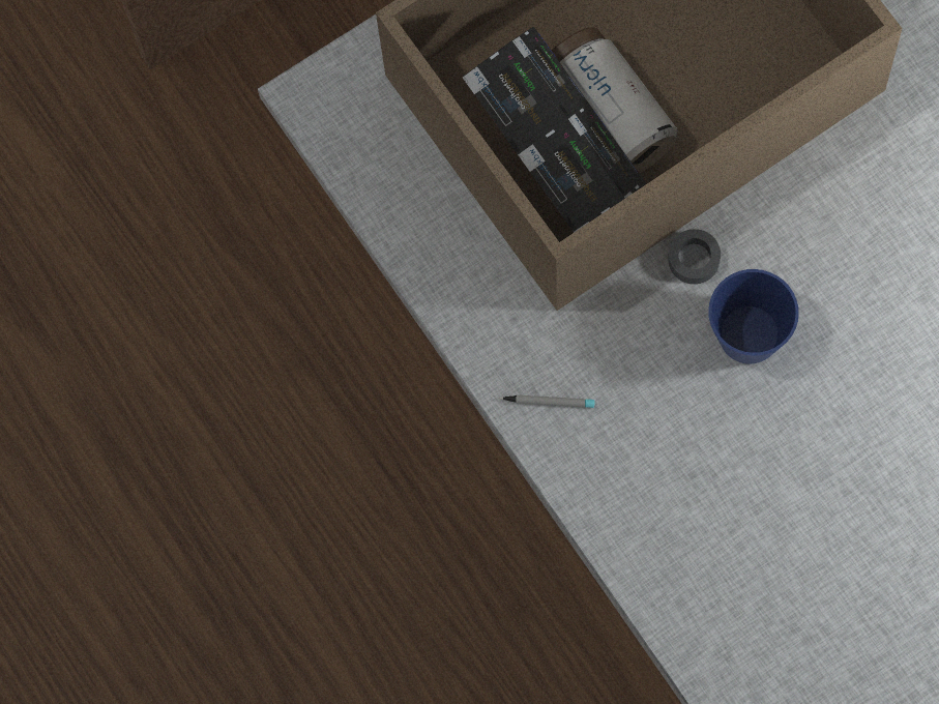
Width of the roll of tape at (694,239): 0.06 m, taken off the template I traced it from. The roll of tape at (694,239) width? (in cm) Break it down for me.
True span = 6.0 cm (given)
There's nothing to calculate: the width is 6.0 cm.
